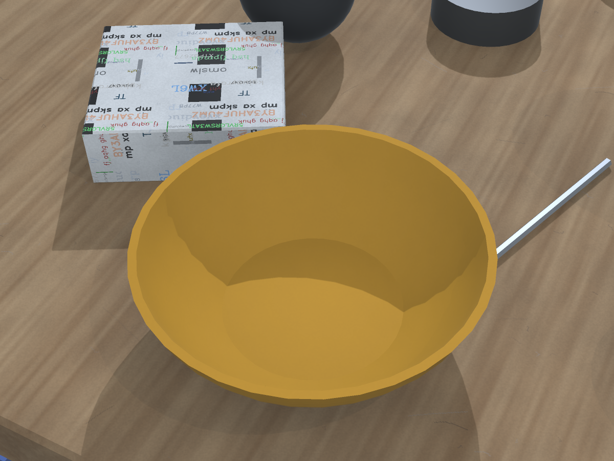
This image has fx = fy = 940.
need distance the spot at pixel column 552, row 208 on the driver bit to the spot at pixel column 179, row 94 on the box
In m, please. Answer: 0.157 metres
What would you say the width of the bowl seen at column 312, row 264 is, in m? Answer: 0.121 metres
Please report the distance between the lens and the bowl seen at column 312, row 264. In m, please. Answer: 0.354 metres
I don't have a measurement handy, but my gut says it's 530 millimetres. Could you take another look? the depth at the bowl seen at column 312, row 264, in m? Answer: 0.354 metres
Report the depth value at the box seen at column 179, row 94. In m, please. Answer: 0.387 metres
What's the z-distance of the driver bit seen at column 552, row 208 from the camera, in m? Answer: 0.373 metres
